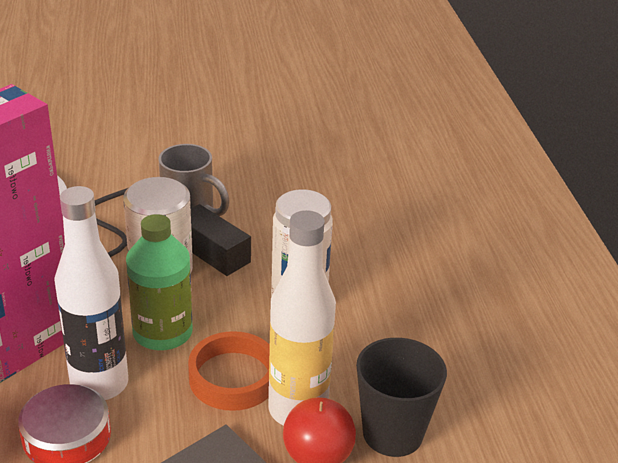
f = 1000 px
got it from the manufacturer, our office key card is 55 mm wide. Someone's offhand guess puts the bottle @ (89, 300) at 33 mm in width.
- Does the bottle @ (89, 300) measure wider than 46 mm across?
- Yes
